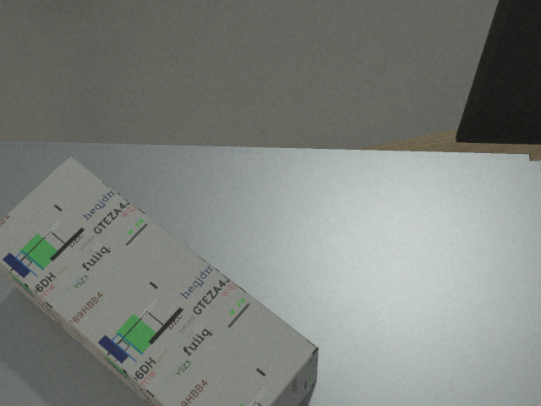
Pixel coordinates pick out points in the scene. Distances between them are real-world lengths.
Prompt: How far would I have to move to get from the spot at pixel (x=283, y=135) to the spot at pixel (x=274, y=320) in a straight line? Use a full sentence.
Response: The vector from the spot at pixel (x=283, y=135) to the spot at pixel (x=274, y=320) has a length of 1609 millimetres.

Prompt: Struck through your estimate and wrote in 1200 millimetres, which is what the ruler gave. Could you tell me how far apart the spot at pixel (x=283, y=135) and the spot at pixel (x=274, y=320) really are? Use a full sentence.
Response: As the crow flies, the spot at pixel (x=283, y=135) to the spot at pixel (x=274, y=320) is 1200 millimetres.

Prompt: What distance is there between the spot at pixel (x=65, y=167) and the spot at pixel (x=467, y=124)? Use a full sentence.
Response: A string stretched from the spot at pixel (x=65, y=167) to the spot at pixel (x=467, y=124) would measure 360 millimetres.

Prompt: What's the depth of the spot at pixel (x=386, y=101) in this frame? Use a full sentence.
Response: The distance from the camera to the spot at pixel (x=386, y=101) is 1548 millimetres.

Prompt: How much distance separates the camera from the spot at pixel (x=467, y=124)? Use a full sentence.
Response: Relative to the camera, the spot at pixel (x=467, y=124) sits at a depth of 625 millimetres.

